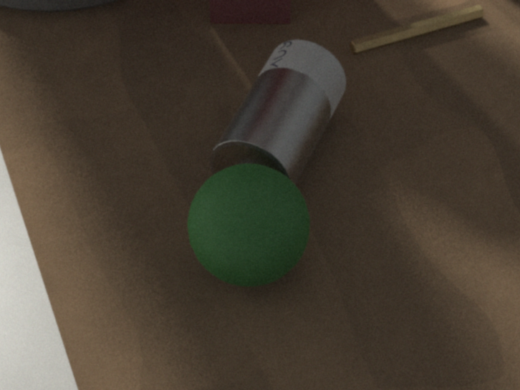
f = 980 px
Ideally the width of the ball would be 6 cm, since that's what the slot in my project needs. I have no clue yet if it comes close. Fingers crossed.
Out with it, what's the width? approximately 4.1 cm
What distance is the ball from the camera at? approximately 32 cm
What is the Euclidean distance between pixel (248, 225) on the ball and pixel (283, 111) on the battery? approximately 6.2 cm
